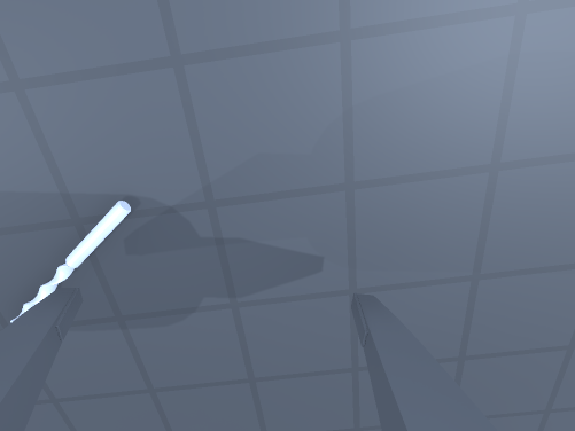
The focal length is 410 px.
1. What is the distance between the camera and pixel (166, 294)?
~16.6 cm
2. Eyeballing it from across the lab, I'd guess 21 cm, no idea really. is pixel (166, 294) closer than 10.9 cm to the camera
No
